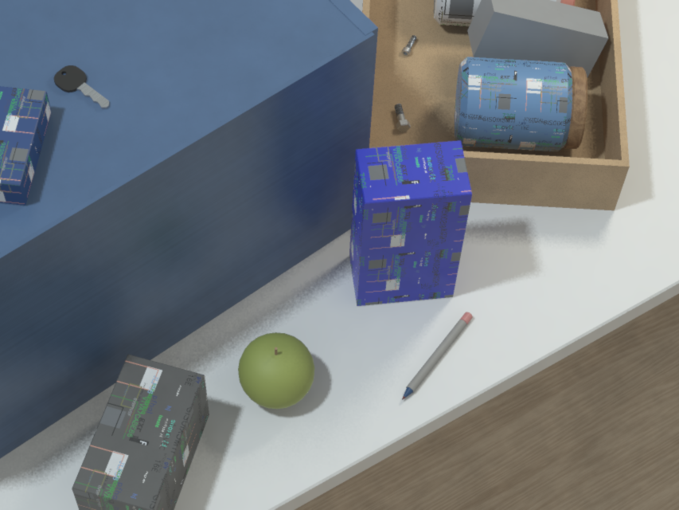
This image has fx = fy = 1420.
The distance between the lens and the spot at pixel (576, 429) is 2074 mm.
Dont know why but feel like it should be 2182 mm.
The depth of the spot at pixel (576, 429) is 2074 mm.
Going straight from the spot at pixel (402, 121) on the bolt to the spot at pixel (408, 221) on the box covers 237 mm.
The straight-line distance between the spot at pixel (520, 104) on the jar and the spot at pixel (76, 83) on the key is 456 mm.
